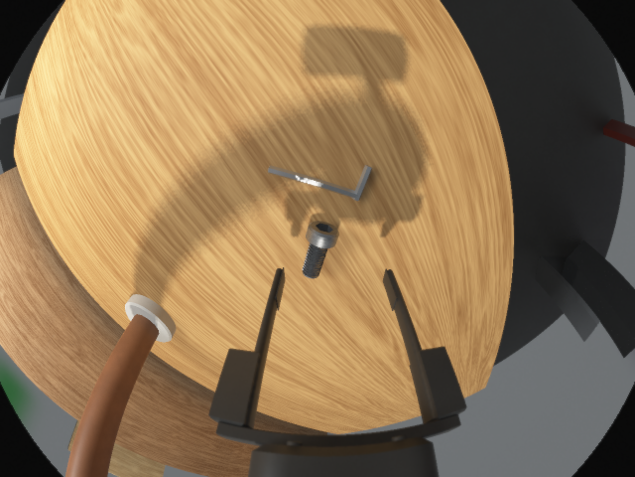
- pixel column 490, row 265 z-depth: 20.2 centimetres
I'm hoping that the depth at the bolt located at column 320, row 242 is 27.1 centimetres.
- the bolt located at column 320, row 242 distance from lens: 15.7 centimetres
